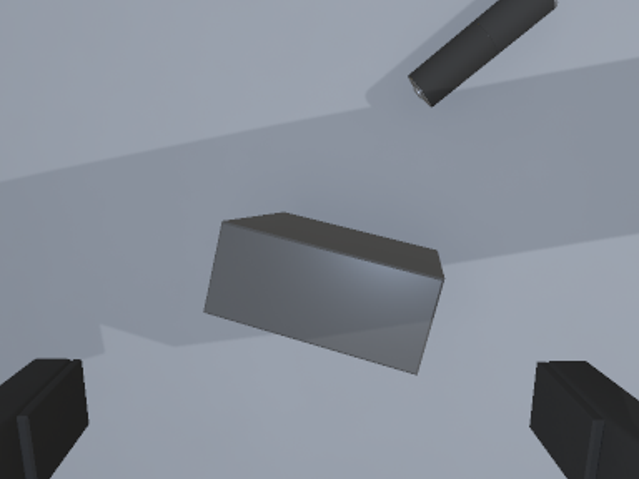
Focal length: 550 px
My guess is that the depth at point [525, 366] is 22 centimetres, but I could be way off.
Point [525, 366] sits 27 centimetres from the camera.
